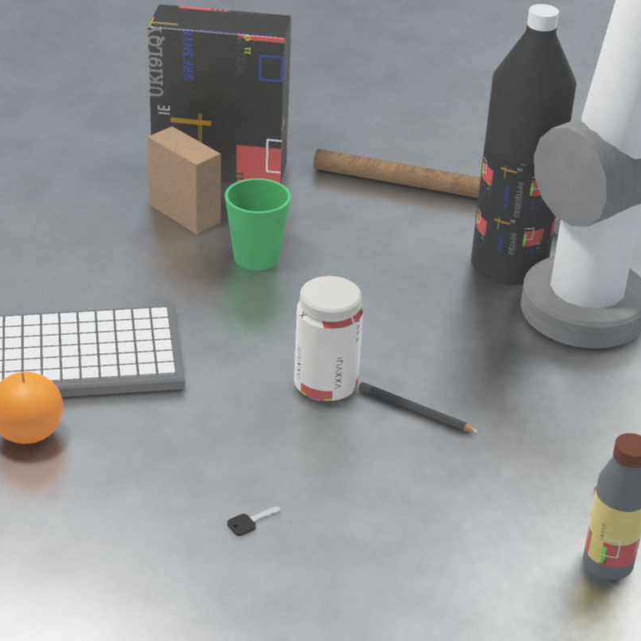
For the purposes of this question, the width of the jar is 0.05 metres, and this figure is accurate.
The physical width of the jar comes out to 0.05 metres.
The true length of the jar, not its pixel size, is 0.1 metres.
